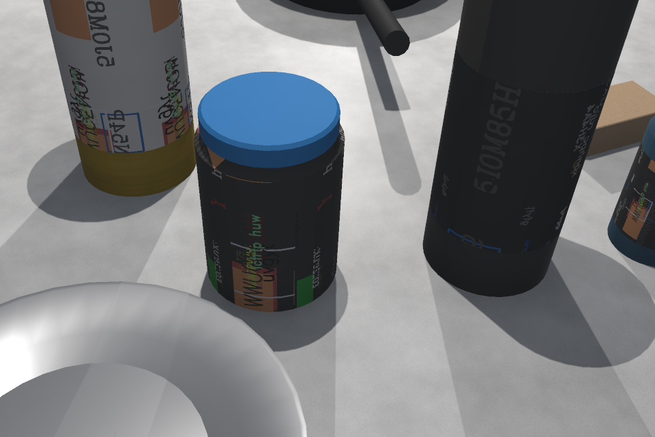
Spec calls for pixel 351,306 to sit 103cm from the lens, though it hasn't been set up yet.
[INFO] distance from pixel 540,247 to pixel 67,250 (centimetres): 31.4
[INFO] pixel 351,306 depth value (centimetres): 46.3
